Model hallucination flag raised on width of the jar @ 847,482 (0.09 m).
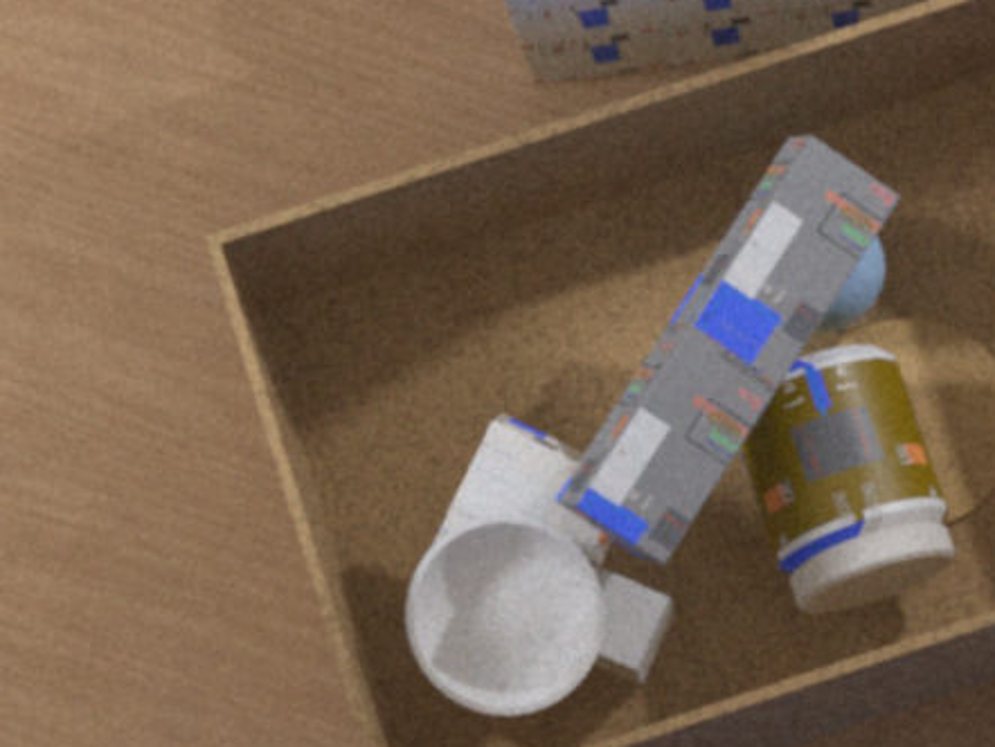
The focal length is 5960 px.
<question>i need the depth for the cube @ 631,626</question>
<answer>2.51 m.</answer>
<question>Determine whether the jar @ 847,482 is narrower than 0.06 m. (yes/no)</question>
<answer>No.</answer>
